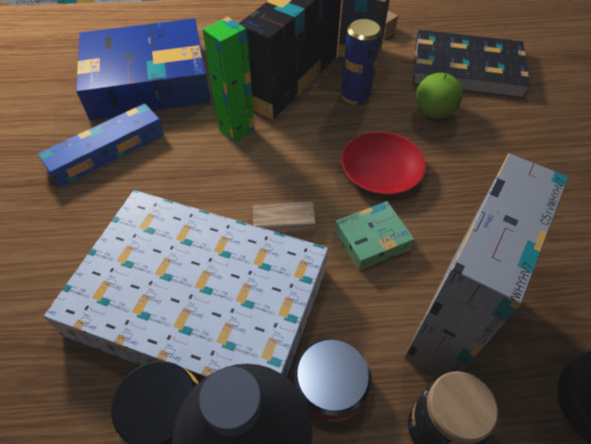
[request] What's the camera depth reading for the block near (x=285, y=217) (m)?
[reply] 0.663 m
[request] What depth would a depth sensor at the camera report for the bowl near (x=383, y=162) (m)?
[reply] 0.746 m
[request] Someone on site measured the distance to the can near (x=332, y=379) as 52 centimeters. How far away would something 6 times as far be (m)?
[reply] 3.12 m
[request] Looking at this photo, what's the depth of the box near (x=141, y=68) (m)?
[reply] 0.791 m
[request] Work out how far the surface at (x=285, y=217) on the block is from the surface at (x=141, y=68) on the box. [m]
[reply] 0.368 m
